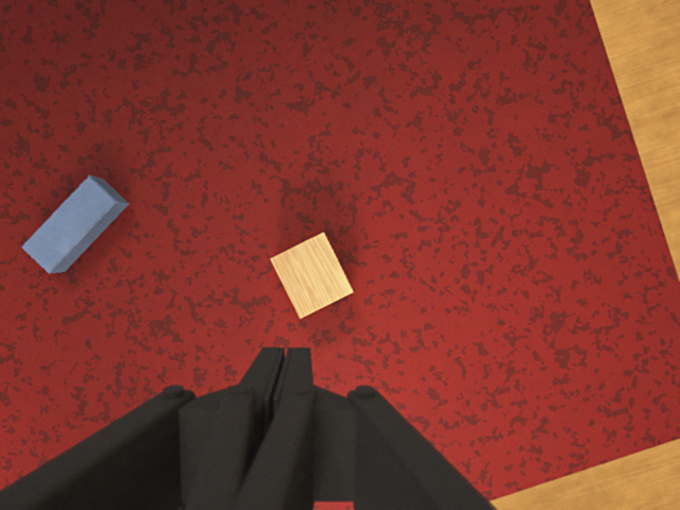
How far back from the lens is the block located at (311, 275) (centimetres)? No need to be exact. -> 34cm.
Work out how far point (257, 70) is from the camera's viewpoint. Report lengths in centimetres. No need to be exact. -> 37cm.
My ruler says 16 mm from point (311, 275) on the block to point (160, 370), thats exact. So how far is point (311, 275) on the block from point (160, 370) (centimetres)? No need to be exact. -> 16 mm can't be right. It looks like about 16cm.
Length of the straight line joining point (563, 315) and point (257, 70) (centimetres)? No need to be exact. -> 34cm.
